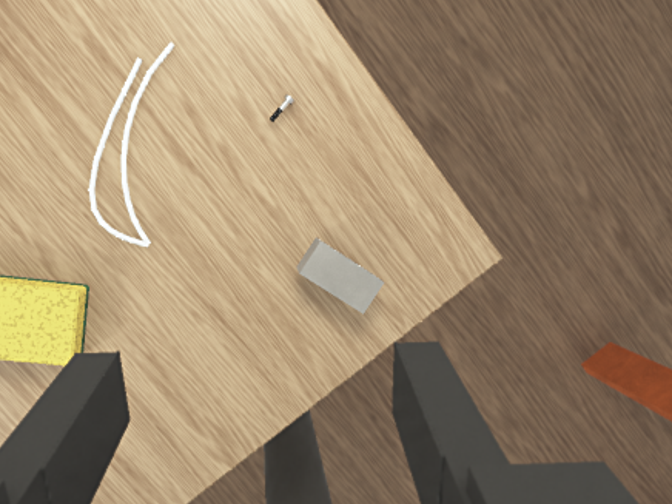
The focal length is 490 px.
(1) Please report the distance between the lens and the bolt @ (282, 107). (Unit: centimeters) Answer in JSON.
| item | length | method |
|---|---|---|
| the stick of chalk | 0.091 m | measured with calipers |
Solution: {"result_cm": 38.1}
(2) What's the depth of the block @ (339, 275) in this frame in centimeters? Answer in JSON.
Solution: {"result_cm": 38.6}
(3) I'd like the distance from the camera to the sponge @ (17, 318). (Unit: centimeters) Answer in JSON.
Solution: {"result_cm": 35.2}
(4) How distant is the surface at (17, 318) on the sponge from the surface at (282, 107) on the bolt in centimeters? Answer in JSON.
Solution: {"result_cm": 26.2}
